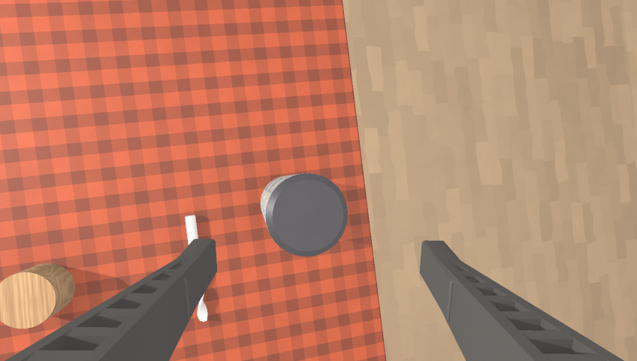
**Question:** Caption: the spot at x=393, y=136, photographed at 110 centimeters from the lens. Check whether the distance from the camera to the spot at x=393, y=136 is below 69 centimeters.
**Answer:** no

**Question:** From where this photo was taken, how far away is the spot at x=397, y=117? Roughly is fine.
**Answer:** Depth: 110 centimeters.

